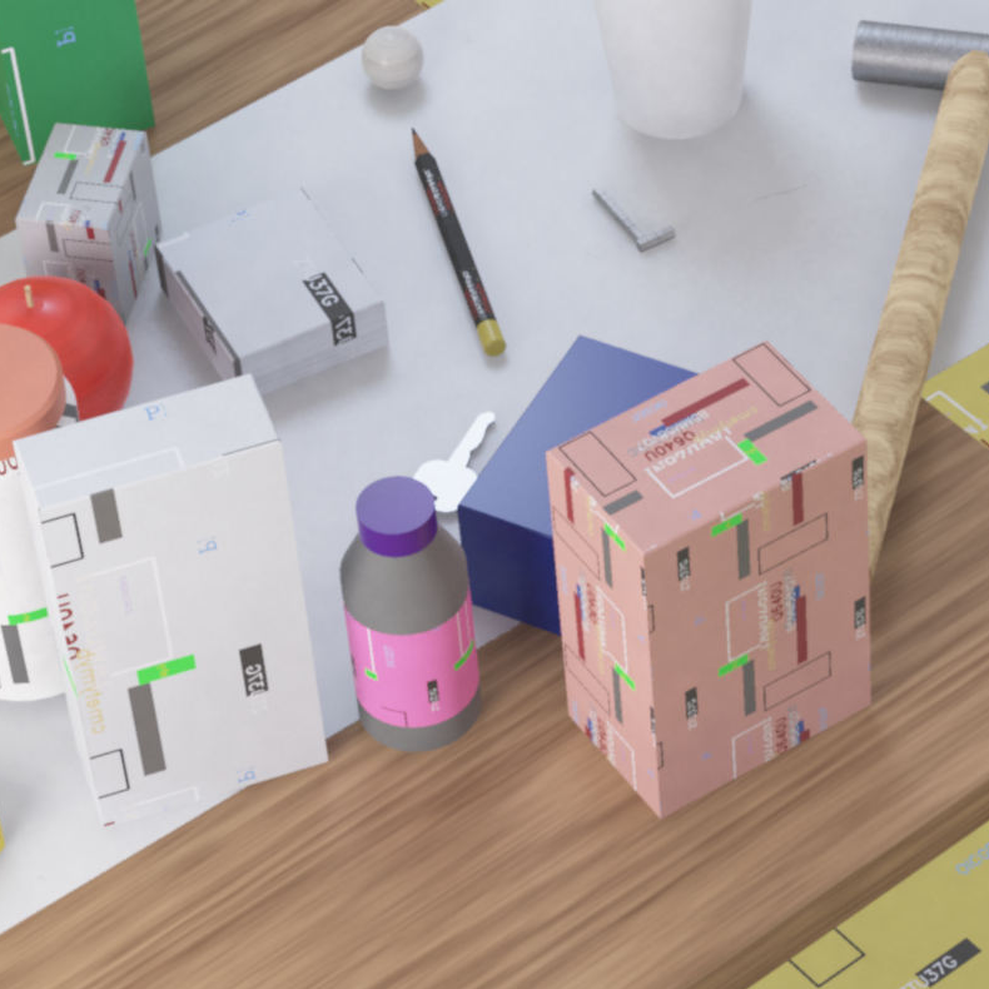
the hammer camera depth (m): 1.93
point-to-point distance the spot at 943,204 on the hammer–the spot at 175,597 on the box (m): 0.43
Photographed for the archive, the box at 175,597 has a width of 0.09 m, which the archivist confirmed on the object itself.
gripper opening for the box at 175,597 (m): 0.09
